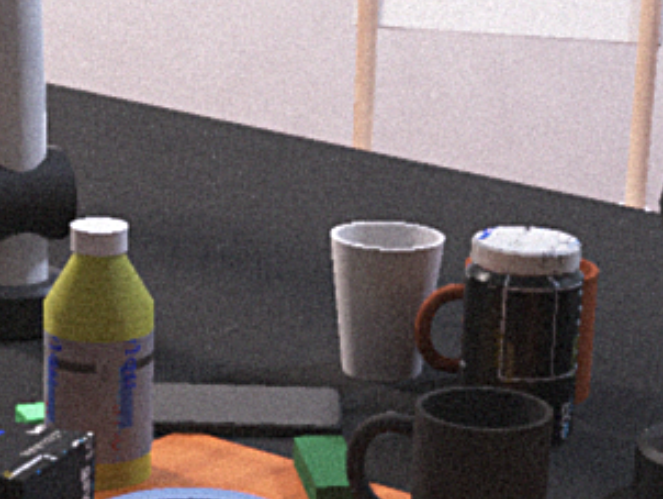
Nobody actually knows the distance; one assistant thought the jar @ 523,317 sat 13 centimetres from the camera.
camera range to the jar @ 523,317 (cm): 118.6
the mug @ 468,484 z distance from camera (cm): 99.3
